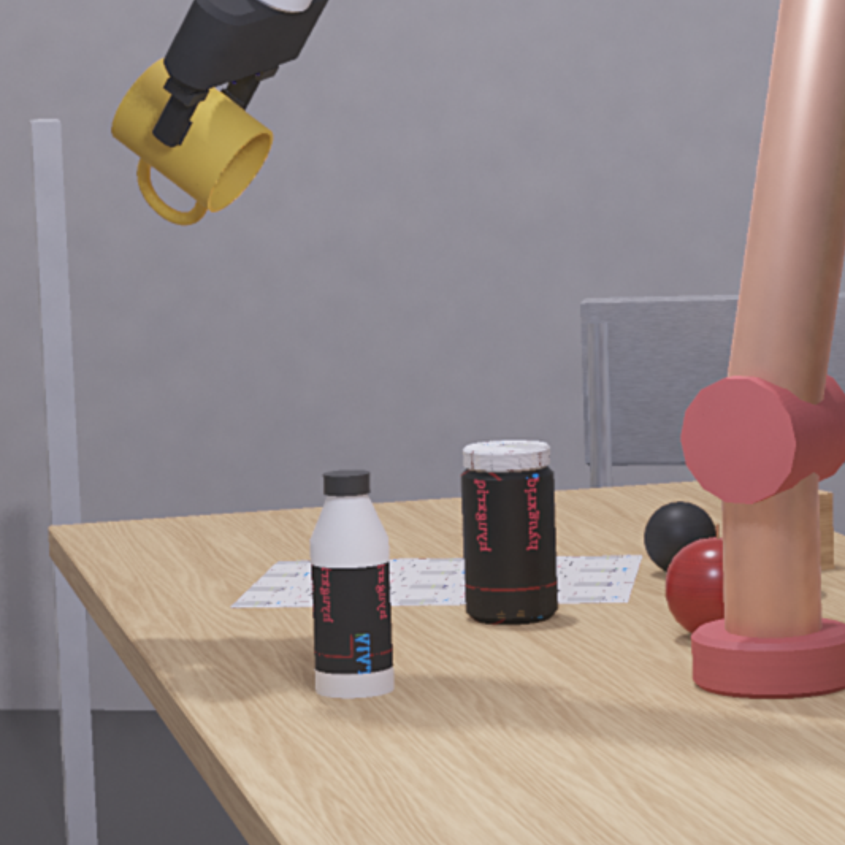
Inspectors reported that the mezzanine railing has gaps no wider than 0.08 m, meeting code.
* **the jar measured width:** 0.07 m
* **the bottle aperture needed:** 0.05 m
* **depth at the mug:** 2.04 m
